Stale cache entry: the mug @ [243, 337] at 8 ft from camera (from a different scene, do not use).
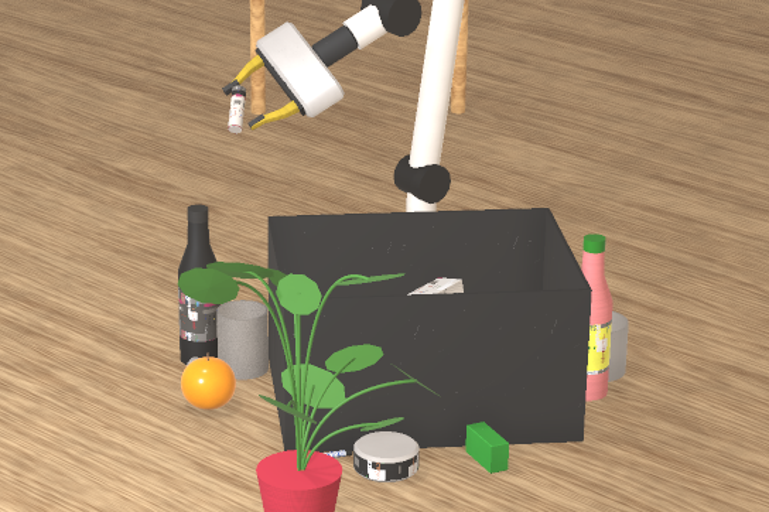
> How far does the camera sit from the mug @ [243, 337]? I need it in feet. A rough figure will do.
About 10 ft
